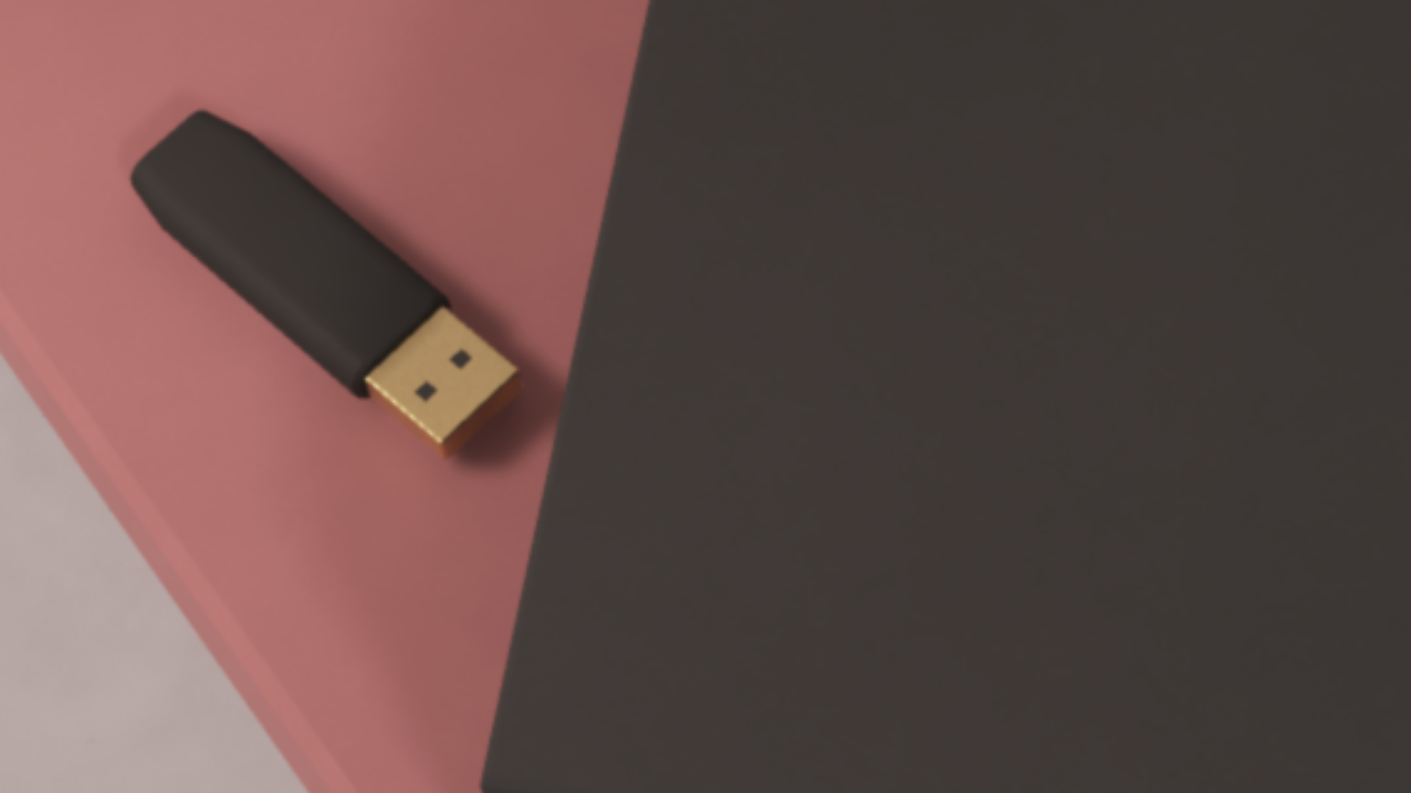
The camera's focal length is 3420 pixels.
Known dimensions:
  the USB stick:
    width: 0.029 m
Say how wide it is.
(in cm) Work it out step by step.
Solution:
Physical size = 2.9 cm (as stated)
There's nothing to calculate: the width is 2.9 cm.
